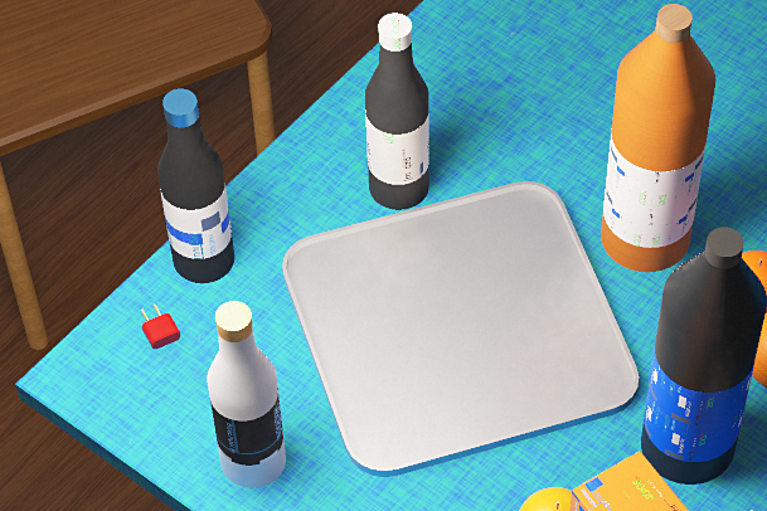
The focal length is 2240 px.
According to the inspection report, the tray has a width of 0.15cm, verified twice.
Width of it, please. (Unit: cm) That 0.15cm doesn't fit this picture. I'd estimate 29cm.
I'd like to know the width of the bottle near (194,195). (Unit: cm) About 6cm.
